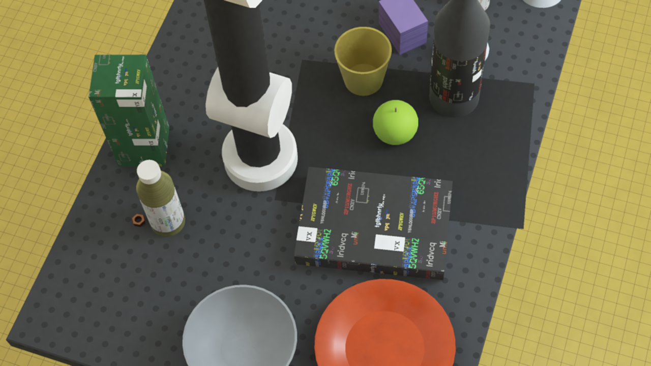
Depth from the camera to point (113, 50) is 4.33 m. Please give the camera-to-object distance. 4.33 m
